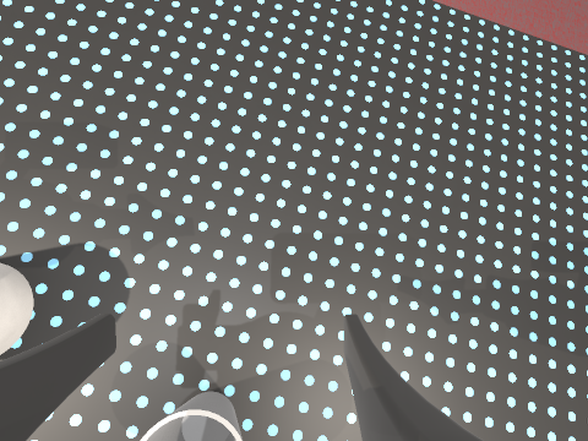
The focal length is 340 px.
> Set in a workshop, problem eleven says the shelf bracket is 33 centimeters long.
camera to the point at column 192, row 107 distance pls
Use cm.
Relative to the camera, the point at column 192, row 107 sits at a depth of 38.8 cm.
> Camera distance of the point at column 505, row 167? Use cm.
Measured from the camera, the point at column 505, row 167 is 42.4 cm away.
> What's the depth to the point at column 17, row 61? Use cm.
The point at column 17, row 61 has a depth from the camera of 37.5 cm.
